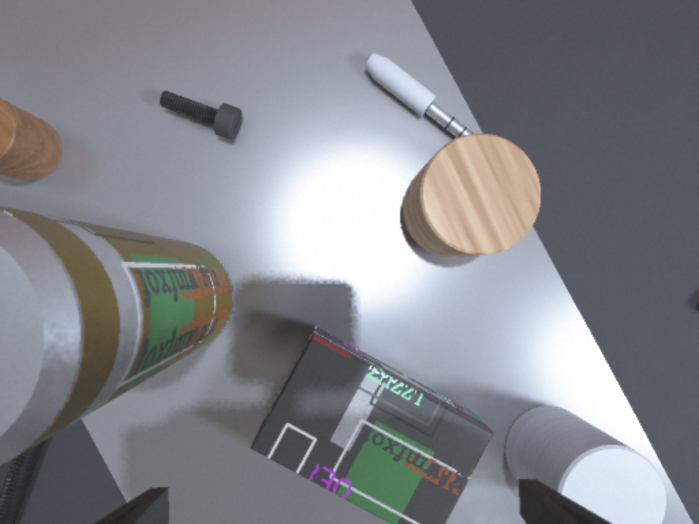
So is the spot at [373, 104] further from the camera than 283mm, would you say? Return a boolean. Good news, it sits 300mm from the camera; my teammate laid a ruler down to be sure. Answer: True
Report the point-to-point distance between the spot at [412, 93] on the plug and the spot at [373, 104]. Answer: 29mm
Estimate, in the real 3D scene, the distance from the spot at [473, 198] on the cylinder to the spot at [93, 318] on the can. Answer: 189mm
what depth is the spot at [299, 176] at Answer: 297mm
